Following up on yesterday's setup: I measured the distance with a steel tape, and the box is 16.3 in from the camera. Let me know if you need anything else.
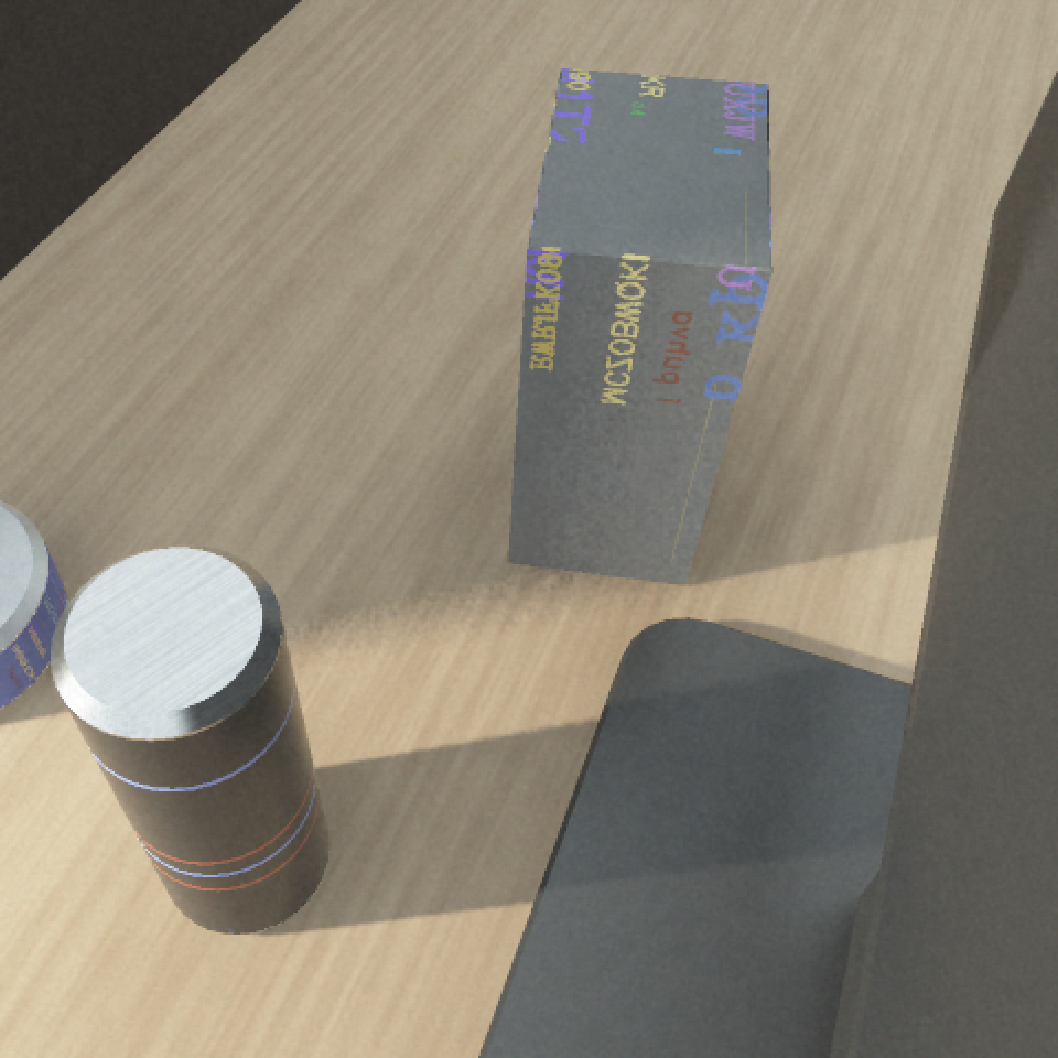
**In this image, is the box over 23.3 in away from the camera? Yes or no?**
no

